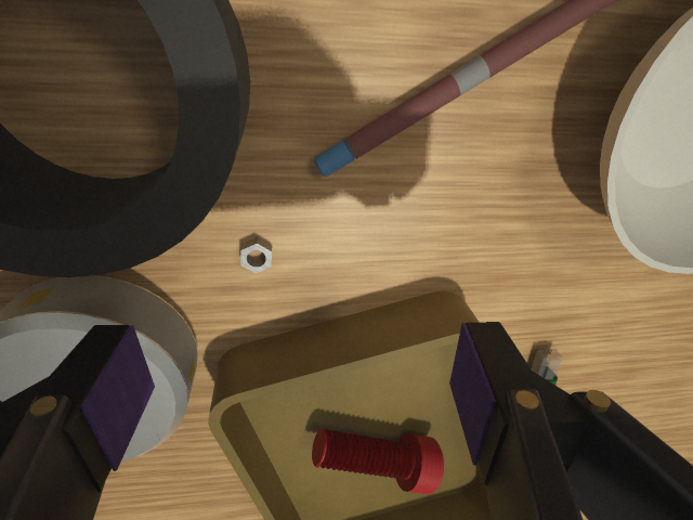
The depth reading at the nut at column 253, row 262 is 18.5 cm.
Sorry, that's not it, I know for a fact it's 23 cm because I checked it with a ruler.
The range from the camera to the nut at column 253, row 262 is 23 cm.
